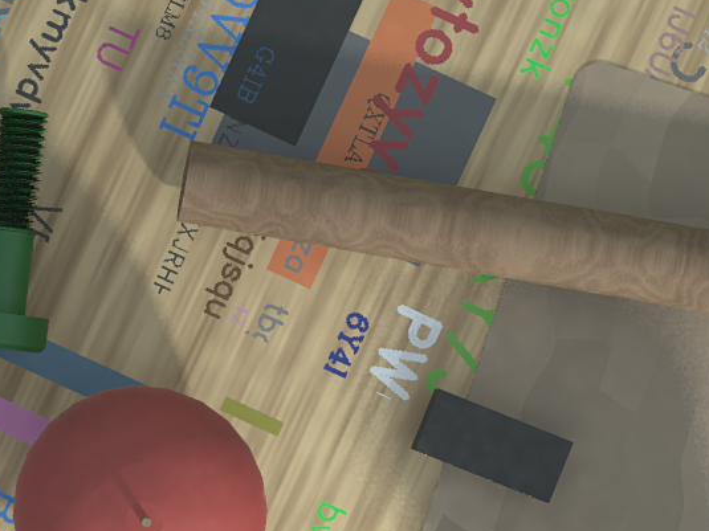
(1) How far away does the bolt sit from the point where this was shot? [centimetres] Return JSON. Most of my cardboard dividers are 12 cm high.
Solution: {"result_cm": 78.5}
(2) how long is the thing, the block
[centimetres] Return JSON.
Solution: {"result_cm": 4.5}
